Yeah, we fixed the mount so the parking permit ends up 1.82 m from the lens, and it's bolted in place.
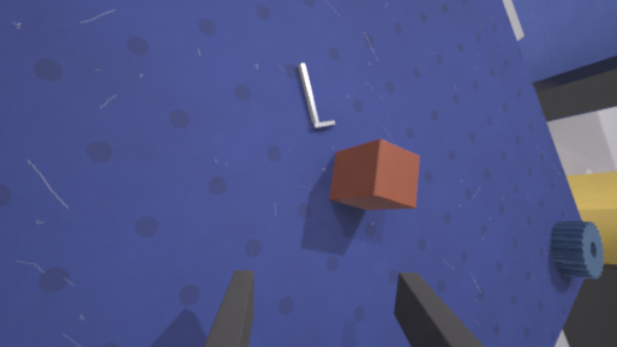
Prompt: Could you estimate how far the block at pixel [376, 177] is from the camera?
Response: About 0.12 m.

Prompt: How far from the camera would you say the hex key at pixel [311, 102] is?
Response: The camera is 0.14 m from the hex key at pixel [311, 102].

